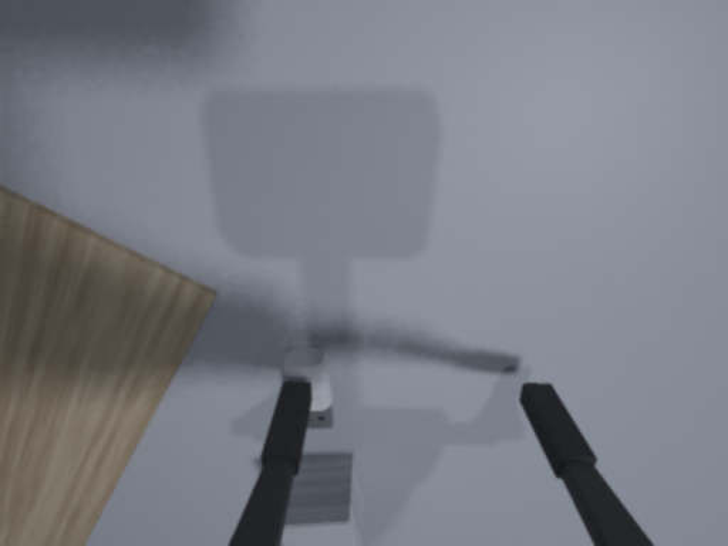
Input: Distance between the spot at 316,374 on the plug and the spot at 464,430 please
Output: The distance from the spot at 316,374 on the plug to the spot at 464,430 is 6.5 centimeters.
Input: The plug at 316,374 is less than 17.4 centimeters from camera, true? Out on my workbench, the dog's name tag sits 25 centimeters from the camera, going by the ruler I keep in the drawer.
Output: Yes
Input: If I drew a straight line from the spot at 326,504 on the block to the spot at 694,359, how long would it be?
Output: The spot at 326,504 on the block and the spot at 694,359 are 13.4 centimeters apart.
